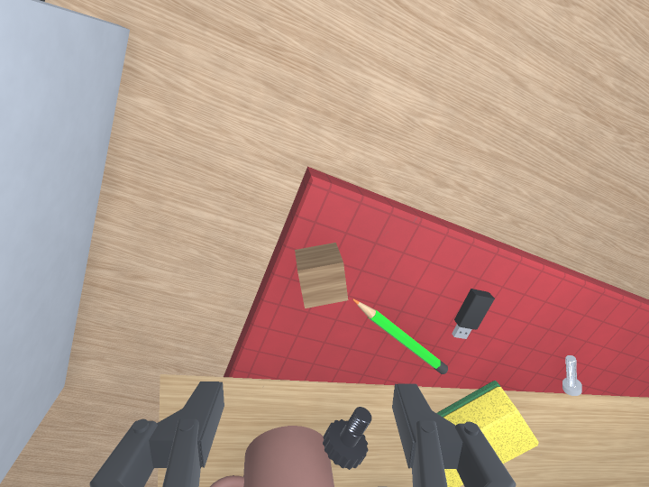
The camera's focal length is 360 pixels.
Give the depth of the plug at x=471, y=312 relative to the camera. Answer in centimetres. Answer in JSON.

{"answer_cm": 27.7}

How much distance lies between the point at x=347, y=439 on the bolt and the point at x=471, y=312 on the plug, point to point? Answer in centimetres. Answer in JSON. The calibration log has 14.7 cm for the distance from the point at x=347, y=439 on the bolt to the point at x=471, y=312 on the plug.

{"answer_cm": 14.7}

